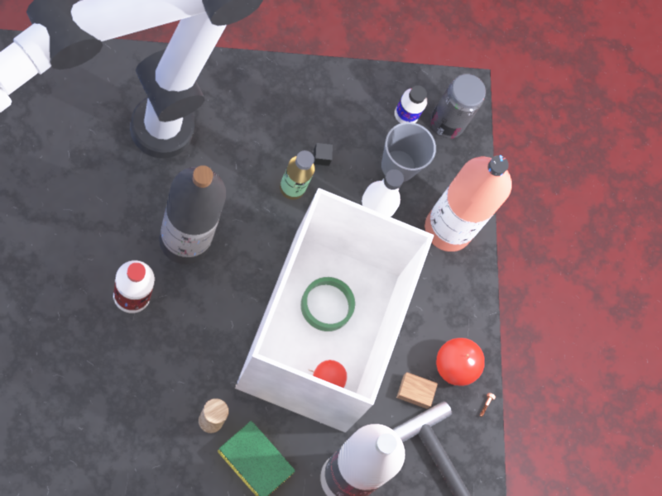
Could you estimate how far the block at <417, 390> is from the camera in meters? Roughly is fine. Approximately 2.5 m.
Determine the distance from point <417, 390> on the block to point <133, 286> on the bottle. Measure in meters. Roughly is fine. Approximately 0.5 m.
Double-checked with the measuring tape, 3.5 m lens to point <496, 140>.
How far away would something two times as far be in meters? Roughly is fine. 7 m.
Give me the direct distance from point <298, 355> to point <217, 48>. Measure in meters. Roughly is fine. Approximately 0.6 m.
